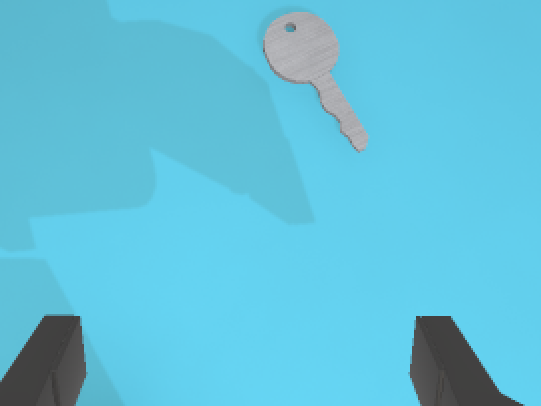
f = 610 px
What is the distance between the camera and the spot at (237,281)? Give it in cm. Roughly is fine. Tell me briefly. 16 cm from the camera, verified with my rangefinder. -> 16 cm, as you mentioned.
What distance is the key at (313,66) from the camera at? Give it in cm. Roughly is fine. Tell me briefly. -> 17 cm.
